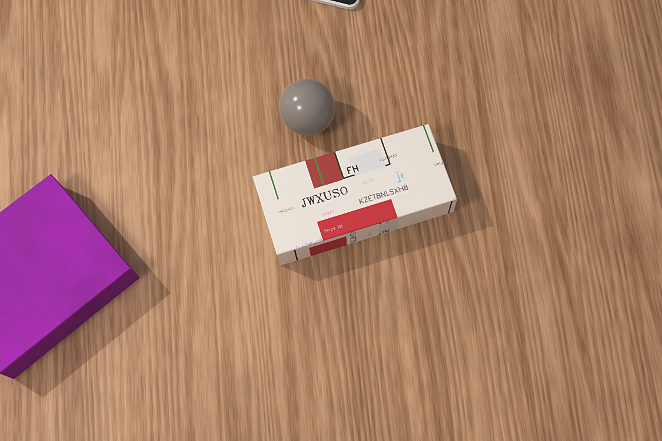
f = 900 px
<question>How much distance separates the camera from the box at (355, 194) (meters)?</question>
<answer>approximately 0.871 metres</answer>
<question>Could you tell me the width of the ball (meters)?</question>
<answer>approximately 0.055 metres</answer>
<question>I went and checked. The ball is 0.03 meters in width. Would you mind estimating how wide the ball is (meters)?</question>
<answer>0.03 metres</answer>
